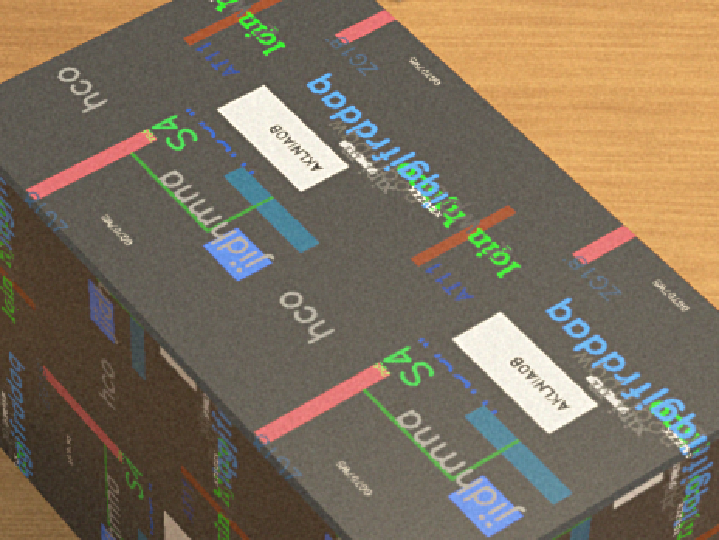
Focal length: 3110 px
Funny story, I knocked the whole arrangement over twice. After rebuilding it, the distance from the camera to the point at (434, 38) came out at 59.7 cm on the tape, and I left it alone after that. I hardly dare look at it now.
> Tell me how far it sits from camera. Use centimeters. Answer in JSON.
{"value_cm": 59.7}
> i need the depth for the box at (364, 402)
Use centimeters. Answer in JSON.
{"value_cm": 43.8}
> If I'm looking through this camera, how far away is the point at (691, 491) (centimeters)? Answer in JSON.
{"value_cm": 44.2}
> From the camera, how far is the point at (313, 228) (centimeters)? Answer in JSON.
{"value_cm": 46.1}
